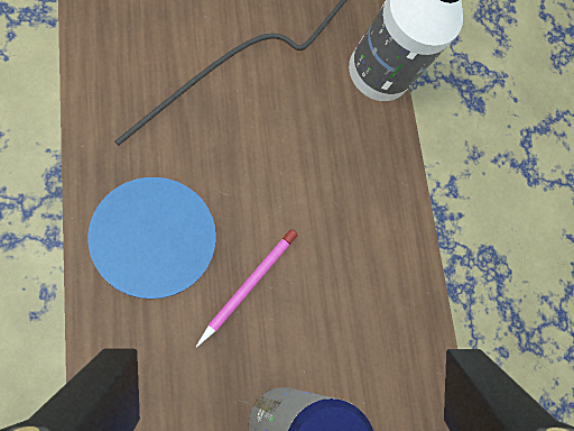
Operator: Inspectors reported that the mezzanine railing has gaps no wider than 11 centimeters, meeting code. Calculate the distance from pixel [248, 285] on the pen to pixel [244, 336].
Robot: 4 centimeters
